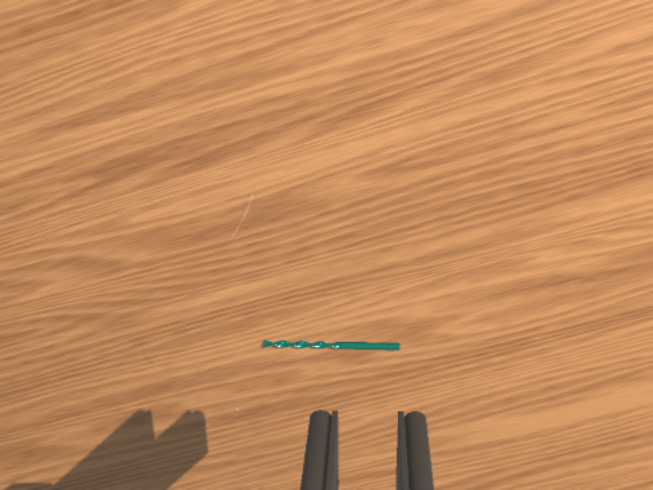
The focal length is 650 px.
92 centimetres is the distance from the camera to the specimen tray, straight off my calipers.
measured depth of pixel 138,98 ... 22.7 centimetres
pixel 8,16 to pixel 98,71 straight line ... 3.2 centimetres
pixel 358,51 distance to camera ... 21.6 centimetres
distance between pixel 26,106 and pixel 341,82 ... 10.9 centimetres
